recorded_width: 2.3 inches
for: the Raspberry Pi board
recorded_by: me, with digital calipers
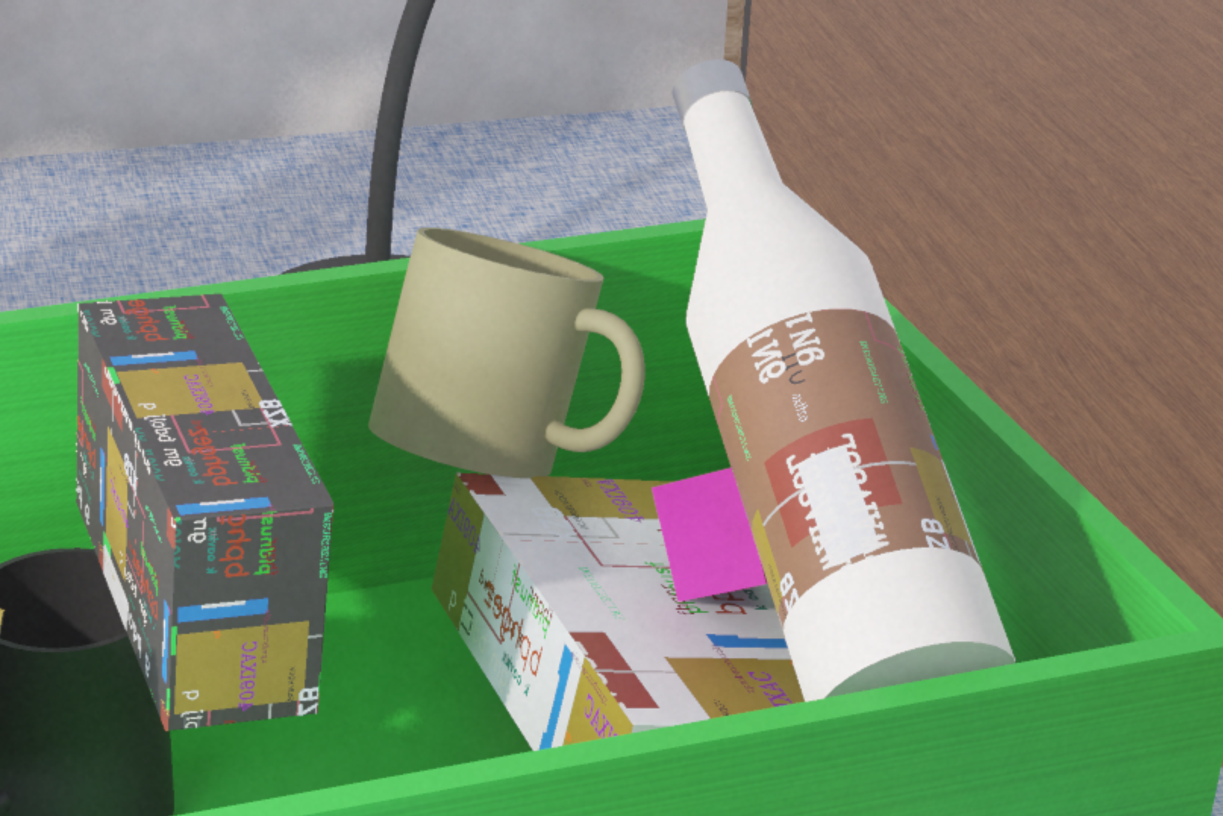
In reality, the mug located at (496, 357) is 4.4 inches wide.
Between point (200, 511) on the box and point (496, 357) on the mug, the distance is 8.6 inches.
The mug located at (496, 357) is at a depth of 44.9 inches.
